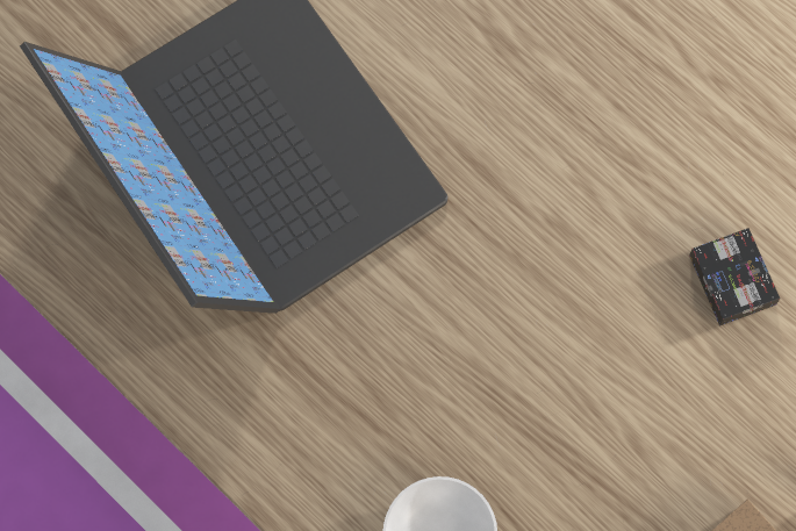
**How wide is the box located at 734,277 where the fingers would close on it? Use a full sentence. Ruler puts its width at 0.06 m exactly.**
The span of the box located at 734,277 from edge to edge is 0.06 m.

